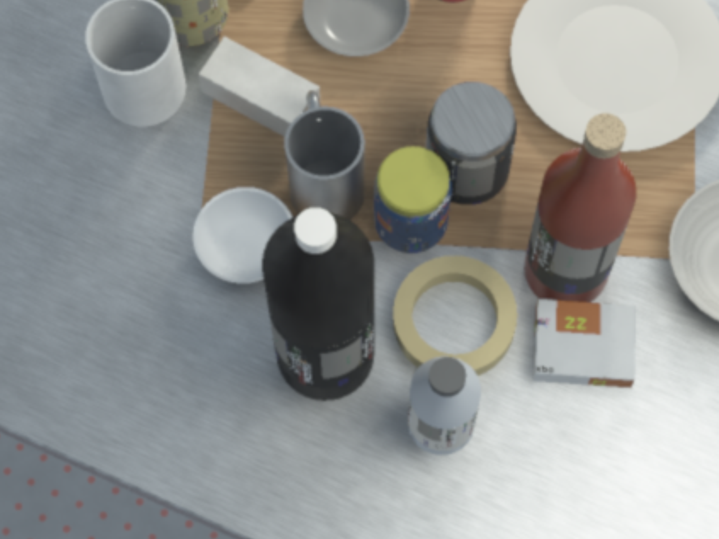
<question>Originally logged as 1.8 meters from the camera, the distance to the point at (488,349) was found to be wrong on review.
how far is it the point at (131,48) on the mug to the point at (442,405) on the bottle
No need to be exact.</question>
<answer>0.5 meters</answer>
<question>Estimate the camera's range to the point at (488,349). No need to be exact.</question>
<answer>1.6 meters</answer>
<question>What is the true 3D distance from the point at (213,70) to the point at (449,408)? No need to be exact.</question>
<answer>0.4 meters</answer>
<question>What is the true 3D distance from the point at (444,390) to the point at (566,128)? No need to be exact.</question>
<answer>0.3 meters</answer>
